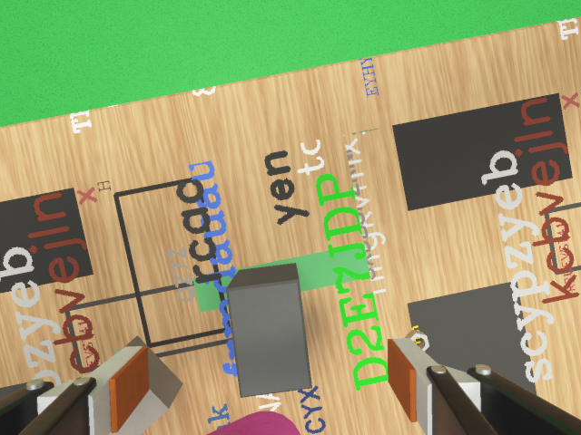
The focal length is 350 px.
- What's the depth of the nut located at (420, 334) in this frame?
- The scene depth at the nut located at (420, 334) is 0.229 m.
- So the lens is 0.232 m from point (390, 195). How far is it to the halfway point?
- Going by the figure you gave, it's 0.116 m.
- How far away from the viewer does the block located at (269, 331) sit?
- The block located at (269, 331) has a depth from the camera of 0.18 m.
